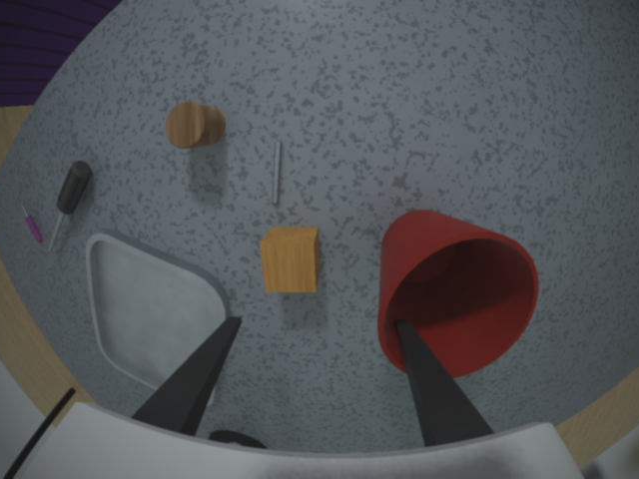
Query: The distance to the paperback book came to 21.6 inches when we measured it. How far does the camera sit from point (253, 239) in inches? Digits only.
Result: 8.6
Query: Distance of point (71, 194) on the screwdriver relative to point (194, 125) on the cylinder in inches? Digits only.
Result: 6.3
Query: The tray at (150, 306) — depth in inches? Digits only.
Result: 9.7
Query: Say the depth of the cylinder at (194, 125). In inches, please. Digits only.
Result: 6.2
